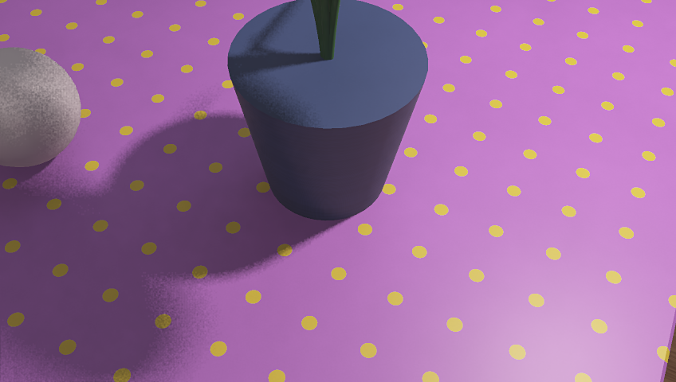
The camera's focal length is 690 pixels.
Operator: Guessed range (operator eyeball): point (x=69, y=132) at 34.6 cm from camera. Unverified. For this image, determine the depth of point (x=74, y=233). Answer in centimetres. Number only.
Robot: 37.5
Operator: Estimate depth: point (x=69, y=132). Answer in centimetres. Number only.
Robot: 38.6
